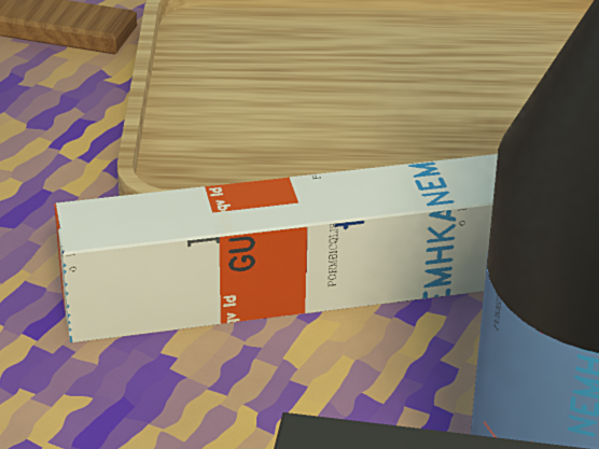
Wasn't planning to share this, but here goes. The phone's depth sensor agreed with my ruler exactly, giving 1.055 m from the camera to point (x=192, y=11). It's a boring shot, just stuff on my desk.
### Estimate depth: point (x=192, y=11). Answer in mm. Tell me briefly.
The camera is separated from point (x=192, y=11) by 1055 mm.

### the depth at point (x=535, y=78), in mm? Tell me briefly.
The distance between the lens and point (x=535, y=78) is 996 mm.

